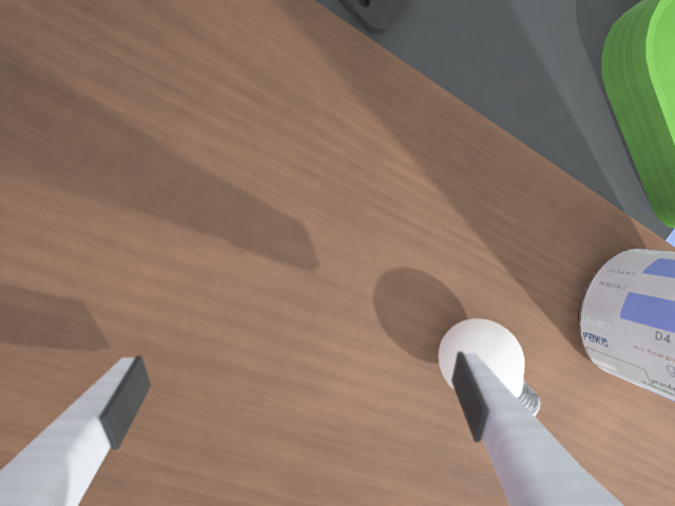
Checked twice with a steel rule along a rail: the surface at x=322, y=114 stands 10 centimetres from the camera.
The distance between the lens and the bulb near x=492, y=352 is 10 centimetres.
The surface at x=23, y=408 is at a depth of 9 centimetres.
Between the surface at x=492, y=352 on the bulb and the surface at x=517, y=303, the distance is 3 centimetres.
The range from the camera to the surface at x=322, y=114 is 10 centimetres.
